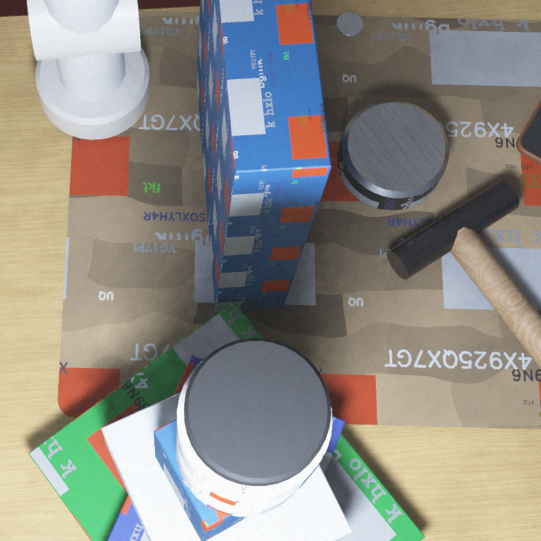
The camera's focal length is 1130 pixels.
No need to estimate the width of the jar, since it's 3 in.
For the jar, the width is 3 in.
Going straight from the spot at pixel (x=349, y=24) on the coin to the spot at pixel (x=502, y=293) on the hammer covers 11 in.
